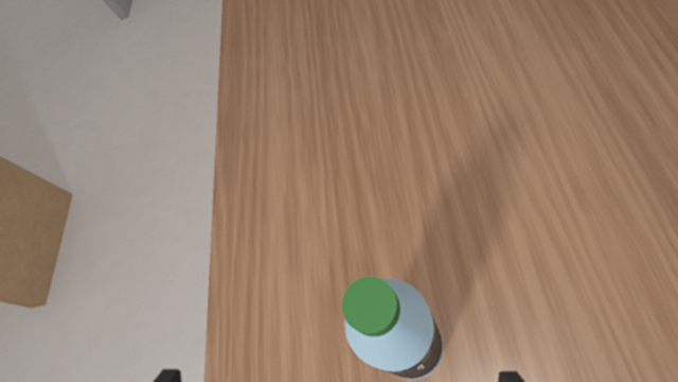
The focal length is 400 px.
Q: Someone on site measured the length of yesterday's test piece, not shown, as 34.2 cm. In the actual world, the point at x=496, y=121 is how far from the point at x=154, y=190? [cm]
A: 146.5
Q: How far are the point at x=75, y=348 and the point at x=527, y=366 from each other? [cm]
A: 152.2
